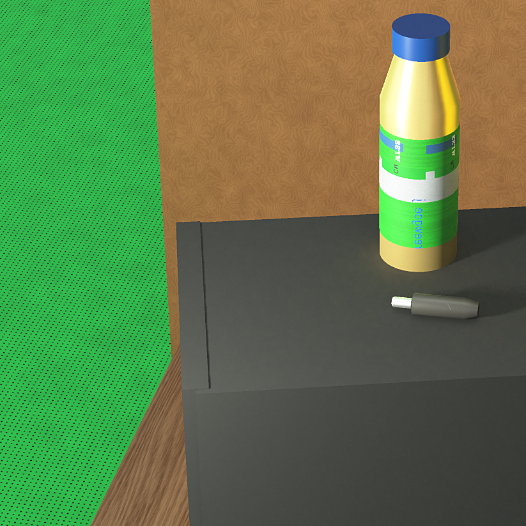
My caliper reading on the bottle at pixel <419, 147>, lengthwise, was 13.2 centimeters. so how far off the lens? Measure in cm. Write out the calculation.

Real size = 13.2 cm (as stated)
Endpoints: (420, 13), (420, 271)
Apparent size = 271 - 13 = 258 px
Focal length ~ 2150 px
Depth = focal length * real size / apparent size = 2150 * 13.2 / 258 = 110.0 cm
